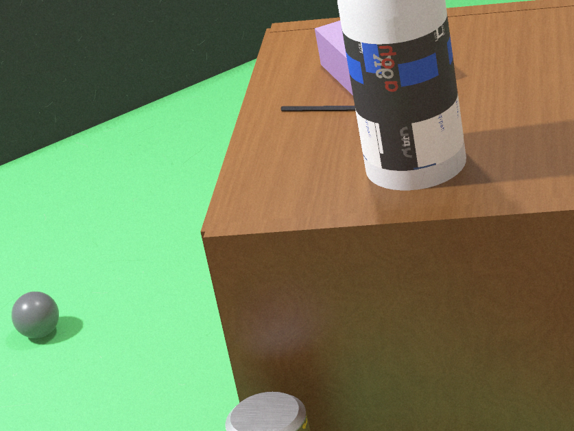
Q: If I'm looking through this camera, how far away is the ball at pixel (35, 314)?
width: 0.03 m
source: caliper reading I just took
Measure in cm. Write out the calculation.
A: Real size ≈ 3.0 cm (as stated)
Endpoints: (11, 314), (58, 314)
Size in pixels = 58 − 11 = 47 px
Focal length ≈ 1730 px
Distance from the camera = focal length × real size / size in pixels = 1730 × 3.0 / 47 = 110.4 cm
